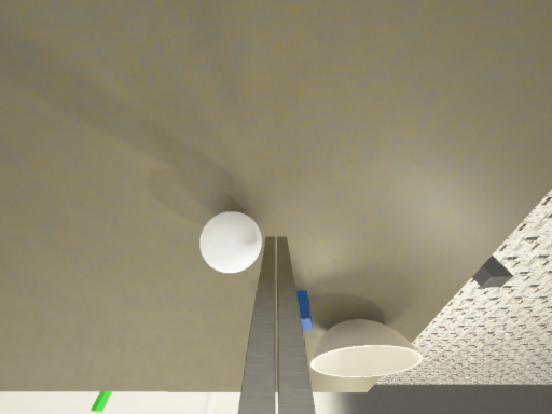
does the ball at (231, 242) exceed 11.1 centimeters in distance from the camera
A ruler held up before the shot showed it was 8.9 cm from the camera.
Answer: no
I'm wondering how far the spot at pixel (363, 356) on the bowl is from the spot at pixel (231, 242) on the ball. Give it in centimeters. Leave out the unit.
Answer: 23
